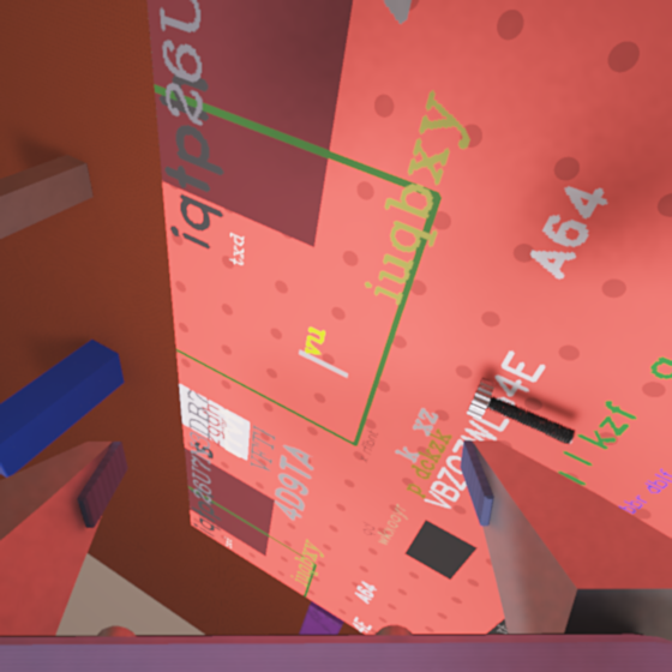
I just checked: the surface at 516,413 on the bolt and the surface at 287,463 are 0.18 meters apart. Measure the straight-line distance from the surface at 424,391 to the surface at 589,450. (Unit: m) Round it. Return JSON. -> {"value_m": 0.08}
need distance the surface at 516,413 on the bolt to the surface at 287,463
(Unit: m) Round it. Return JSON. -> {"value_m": 0.18}
